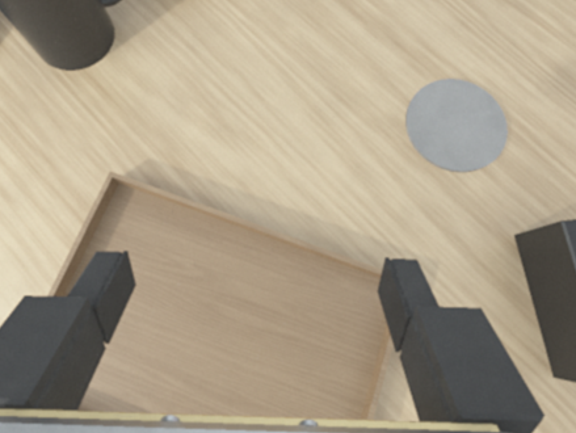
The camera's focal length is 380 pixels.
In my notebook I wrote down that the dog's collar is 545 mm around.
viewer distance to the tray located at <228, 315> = 333 mm.
